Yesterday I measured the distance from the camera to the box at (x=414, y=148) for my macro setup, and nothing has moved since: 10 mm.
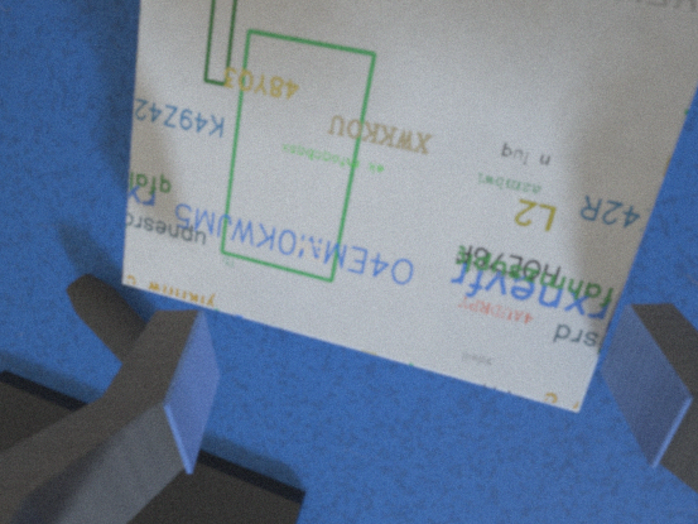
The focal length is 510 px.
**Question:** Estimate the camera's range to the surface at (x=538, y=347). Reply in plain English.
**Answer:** It's roughly 10.8 centimetres from the lens.

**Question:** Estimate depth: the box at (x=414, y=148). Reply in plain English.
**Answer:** It looks closer to 10.5 centimetres, so I'd double-check that 10 mm.

